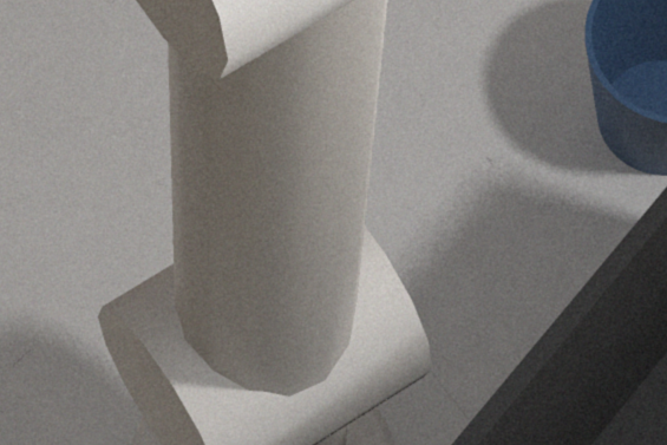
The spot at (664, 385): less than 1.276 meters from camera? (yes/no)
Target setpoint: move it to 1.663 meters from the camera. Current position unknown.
no

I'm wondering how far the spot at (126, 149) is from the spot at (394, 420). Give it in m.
0.179 meters

